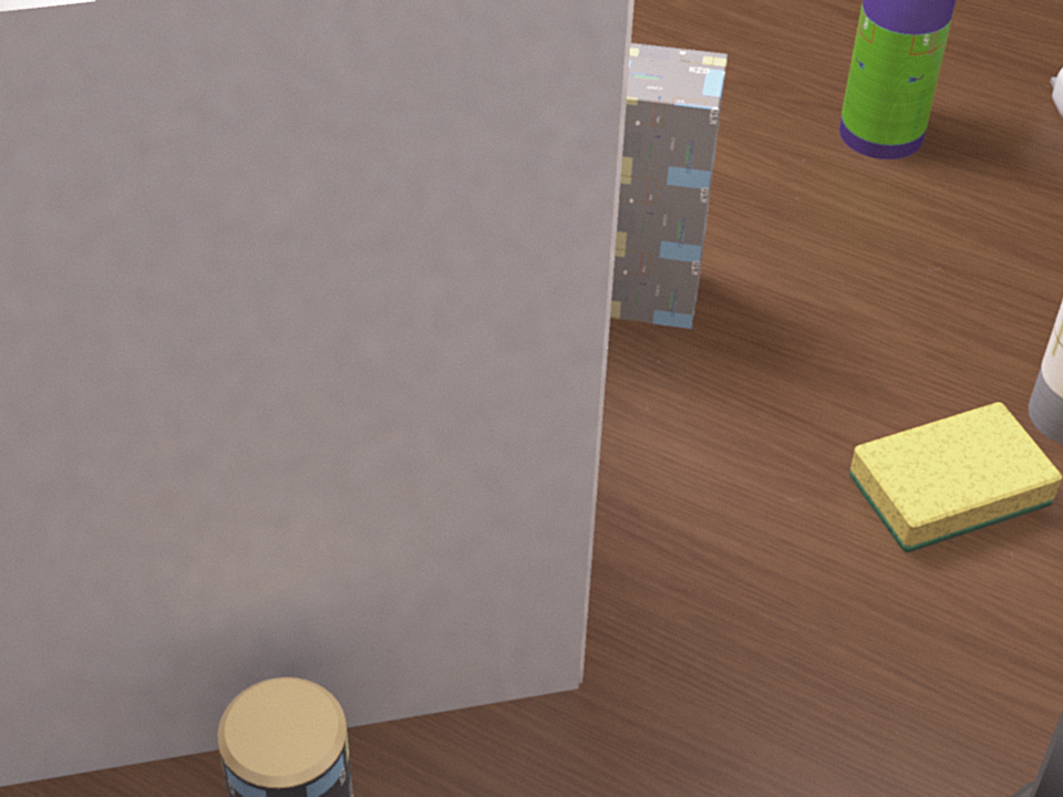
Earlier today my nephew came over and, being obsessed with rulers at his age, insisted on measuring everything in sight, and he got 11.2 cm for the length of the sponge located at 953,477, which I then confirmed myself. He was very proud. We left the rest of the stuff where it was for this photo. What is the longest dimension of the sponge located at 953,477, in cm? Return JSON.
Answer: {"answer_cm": 11.2}
